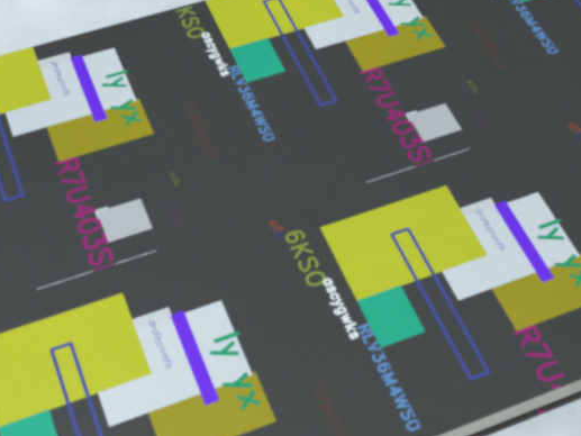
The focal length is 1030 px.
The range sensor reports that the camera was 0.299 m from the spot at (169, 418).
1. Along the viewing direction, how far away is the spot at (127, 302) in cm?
Approximately 32 centimeters.
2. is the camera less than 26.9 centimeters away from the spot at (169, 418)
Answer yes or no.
No.
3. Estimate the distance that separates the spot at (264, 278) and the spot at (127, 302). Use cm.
Approximately 4.3 centimeters.
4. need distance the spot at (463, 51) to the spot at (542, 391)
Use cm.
Approximately 13.6 centimeters.
